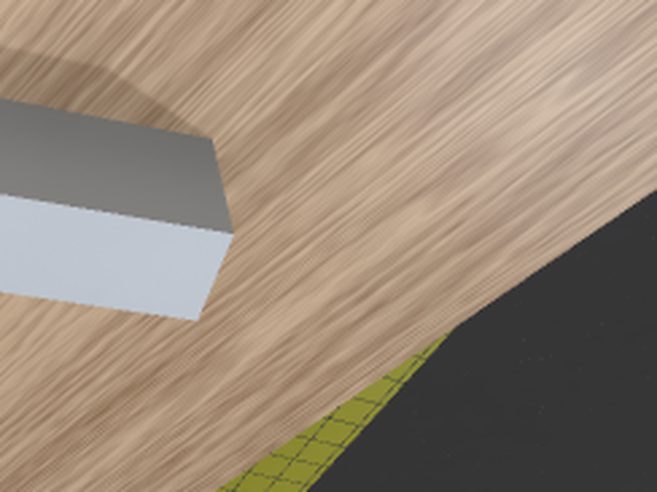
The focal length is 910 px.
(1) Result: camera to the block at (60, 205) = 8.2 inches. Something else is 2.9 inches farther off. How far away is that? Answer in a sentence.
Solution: That would be 11.1 inches.
